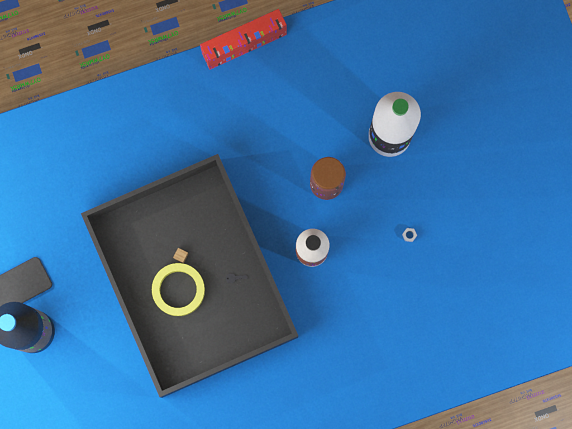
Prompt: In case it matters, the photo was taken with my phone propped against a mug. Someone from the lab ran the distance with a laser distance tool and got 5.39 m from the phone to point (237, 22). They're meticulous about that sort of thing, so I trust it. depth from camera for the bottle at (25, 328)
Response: 3.83 m

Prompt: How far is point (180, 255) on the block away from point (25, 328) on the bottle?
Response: 0.51 m

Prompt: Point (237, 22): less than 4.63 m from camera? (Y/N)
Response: N

